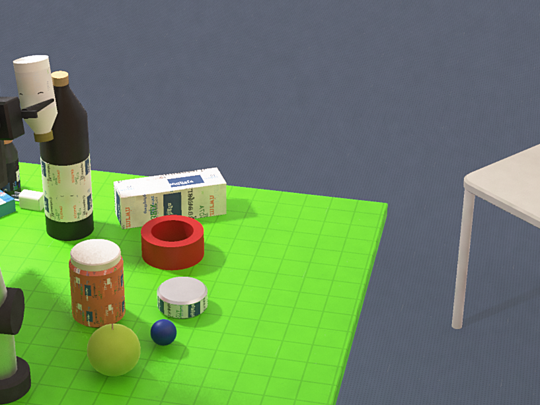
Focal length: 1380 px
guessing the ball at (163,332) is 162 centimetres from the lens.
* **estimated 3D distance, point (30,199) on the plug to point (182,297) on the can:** 46 centimetres
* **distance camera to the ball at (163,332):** 220 centimetres
